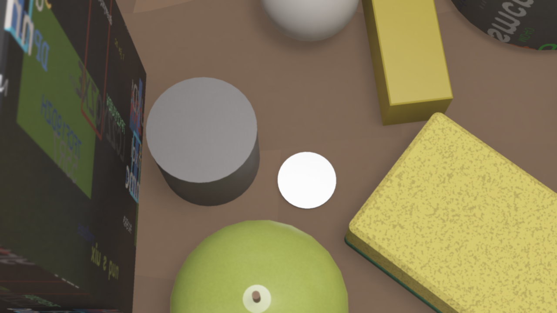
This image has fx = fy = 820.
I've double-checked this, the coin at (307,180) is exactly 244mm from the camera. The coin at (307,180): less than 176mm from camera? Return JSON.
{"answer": false}

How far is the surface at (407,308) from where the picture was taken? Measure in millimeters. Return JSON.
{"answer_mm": 235}

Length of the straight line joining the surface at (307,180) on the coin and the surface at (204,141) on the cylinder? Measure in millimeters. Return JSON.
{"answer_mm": 39}

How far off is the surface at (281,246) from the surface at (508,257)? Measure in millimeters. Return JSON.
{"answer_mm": 63}

